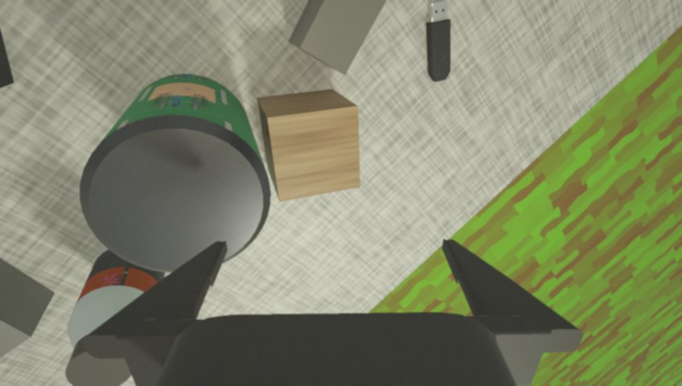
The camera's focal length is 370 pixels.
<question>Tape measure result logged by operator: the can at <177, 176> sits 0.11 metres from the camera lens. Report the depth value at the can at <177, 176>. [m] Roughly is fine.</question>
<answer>The answer is 0.11 metres.</answer>
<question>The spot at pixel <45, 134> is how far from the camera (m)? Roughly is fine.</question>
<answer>0.17 metres from the camera.</answer>
